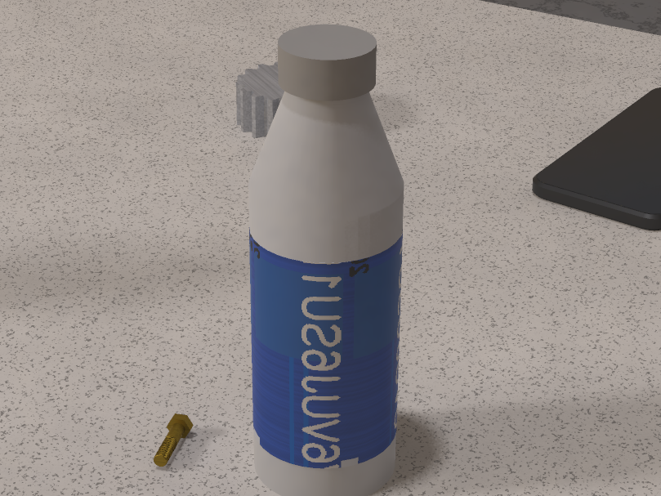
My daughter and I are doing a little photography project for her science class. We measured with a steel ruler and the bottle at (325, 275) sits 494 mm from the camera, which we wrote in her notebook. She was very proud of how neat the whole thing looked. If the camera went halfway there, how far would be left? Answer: 247 mm
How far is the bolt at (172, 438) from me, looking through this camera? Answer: 560 mm
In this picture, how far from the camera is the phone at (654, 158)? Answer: 760 mm
